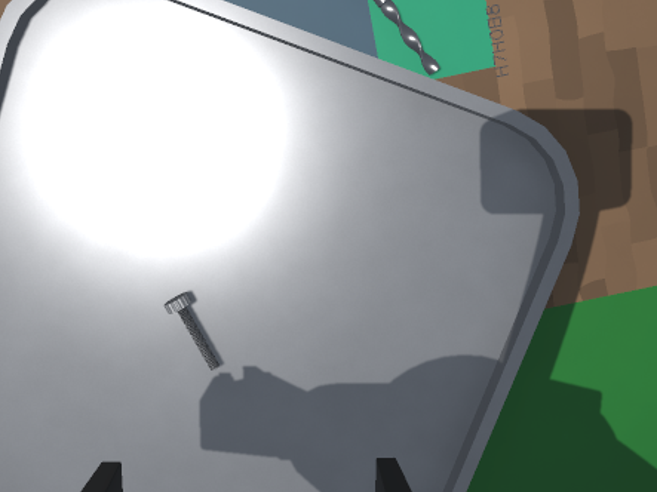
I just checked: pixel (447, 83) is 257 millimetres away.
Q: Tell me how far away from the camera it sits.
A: 257 millimetres
